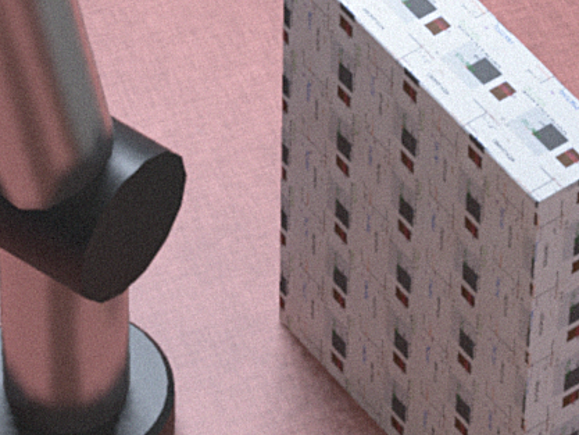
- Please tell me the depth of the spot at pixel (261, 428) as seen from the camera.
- Around 300 centimetres.
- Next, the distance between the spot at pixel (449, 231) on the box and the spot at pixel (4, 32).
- Straight line: 27 centimetres.
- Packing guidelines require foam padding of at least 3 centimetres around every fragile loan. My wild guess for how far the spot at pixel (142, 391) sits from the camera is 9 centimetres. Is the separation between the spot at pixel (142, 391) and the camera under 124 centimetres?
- No
